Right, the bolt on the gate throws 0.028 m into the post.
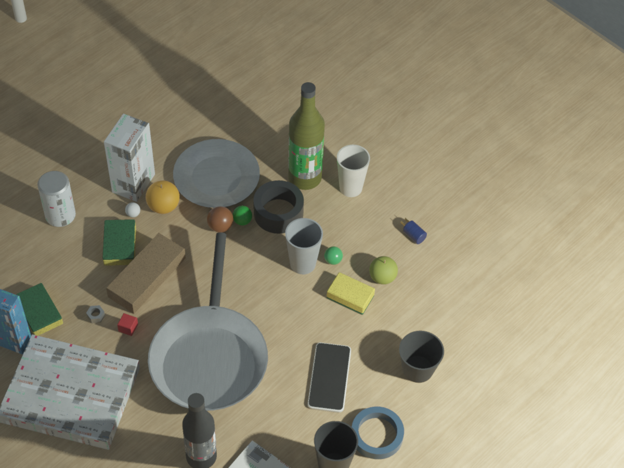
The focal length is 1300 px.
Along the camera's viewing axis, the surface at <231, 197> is 2.86 m out.
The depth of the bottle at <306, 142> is 2.75 m.
